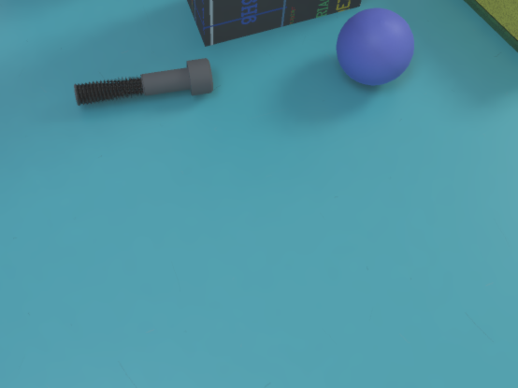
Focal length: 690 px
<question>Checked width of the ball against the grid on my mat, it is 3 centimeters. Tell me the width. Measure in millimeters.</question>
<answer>30</answer>
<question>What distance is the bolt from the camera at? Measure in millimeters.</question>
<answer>277</answer>
